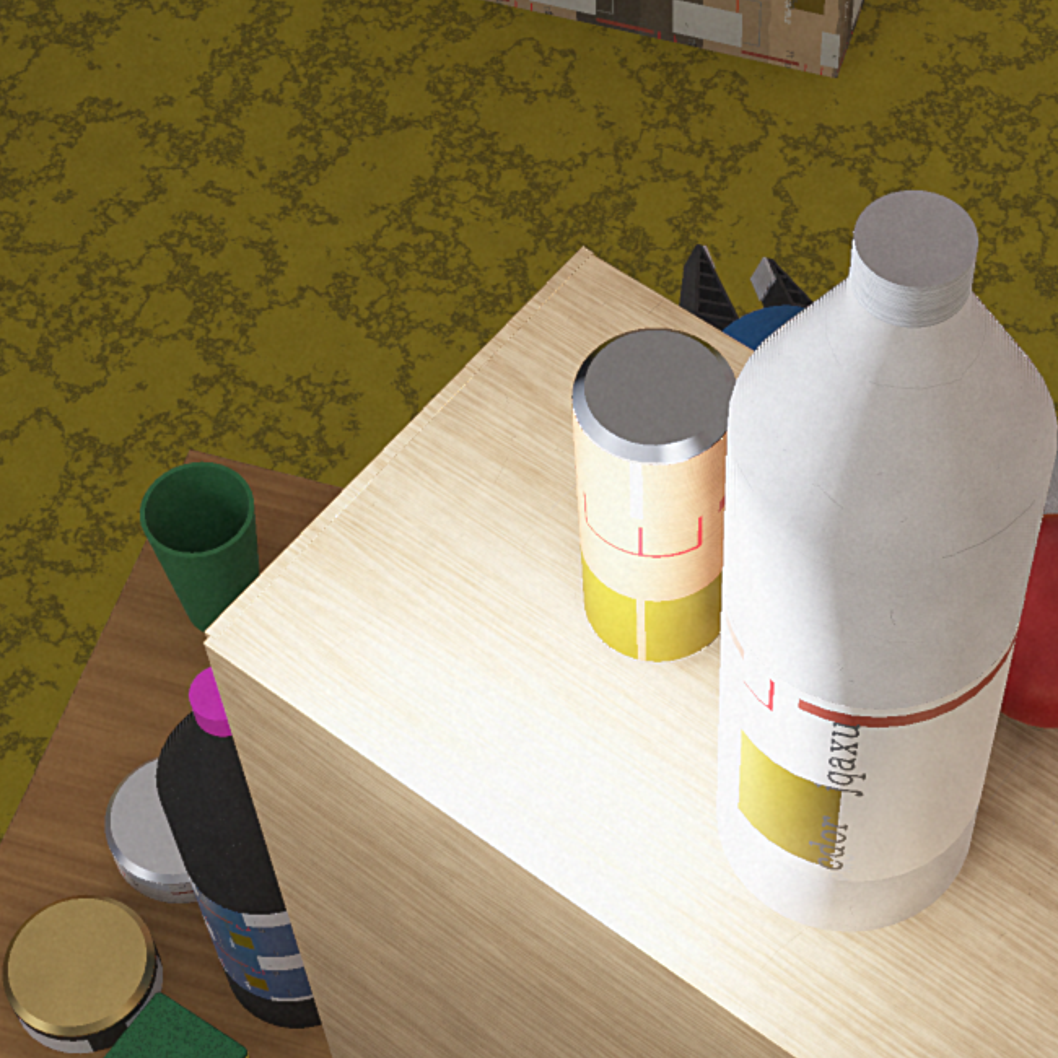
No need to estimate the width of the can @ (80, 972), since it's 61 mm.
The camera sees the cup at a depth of 1125 mm.
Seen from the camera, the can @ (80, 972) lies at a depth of 1031 mm.
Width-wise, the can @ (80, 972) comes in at 61 mm.
